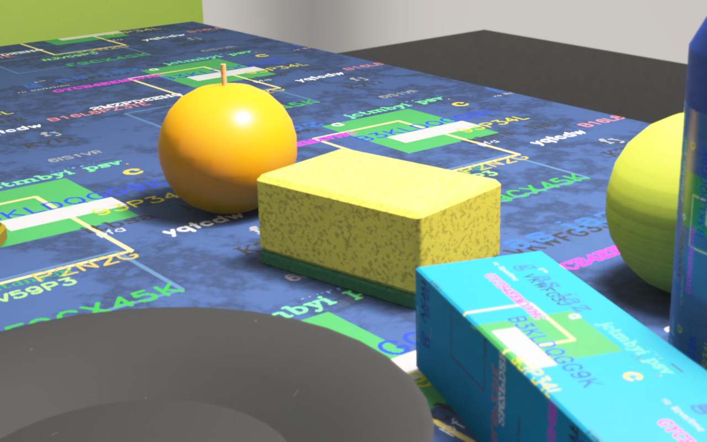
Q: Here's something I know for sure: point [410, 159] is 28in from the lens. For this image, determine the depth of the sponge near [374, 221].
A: 19.4in
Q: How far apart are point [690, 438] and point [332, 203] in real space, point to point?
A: 9.2in
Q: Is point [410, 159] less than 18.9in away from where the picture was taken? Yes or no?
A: no
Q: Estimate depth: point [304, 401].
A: 15.5in
